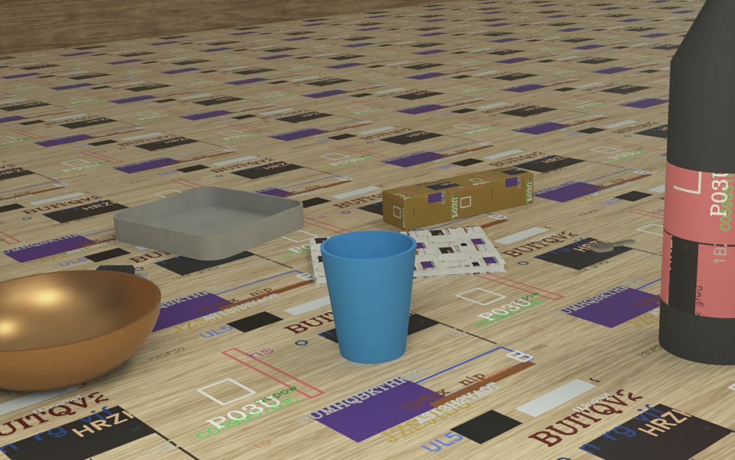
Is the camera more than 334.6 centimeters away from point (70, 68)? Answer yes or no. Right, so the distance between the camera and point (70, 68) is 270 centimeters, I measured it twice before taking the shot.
no
